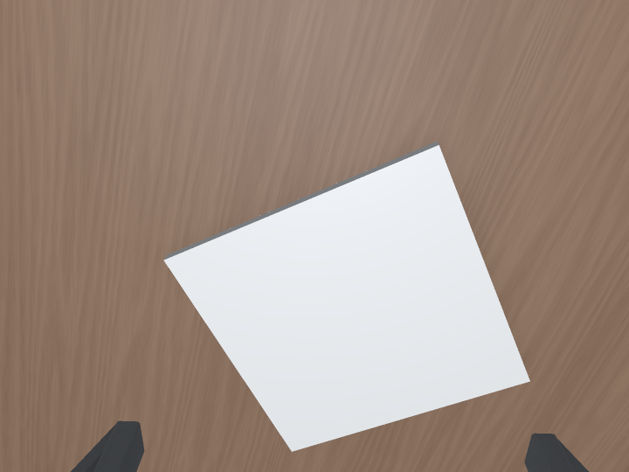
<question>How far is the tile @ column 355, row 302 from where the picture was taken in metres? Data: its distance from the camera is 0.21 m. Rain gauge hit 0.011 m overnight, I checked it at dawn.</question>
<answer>0.21</answer>
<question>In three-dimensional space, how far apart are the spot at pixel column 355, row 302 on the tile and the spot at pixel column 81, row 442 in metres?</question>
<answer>0.157</answer>
